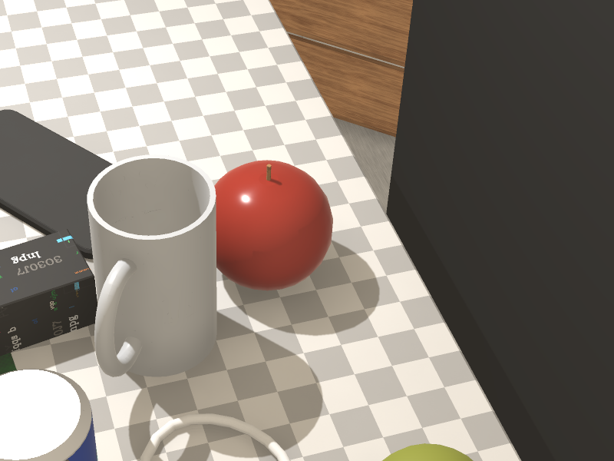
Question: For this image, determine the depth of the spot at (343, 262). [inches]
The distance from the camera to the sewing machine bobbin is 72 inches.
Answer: The spot at (343, 262) sits about 29 inches away.

